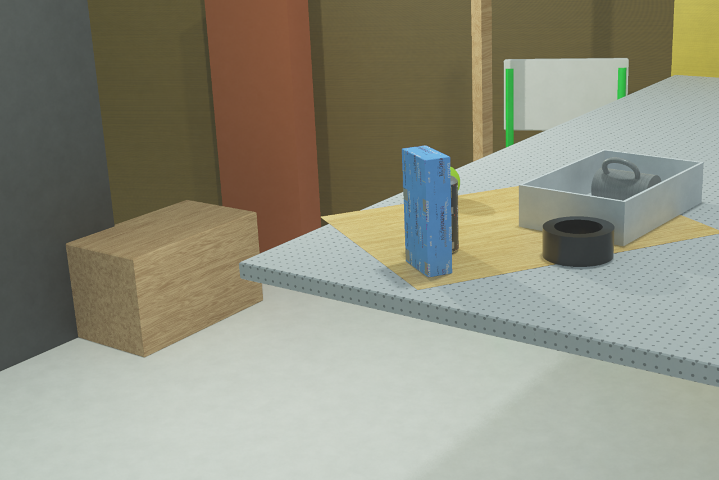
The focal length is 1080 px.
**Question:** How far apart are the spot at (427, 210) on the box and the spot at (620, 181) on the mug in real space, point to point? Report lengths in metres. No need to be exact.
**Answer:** I'd say 0.5 m.

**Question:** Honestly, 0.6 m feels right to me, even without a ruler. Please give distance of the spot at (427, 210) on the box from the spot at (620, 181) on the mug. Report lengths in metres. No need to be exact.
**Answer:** About 0.5 m apart.

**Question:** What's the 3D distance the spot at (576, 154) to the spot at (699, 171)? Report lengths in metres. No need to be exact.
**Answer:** It comes to 0.4 m.

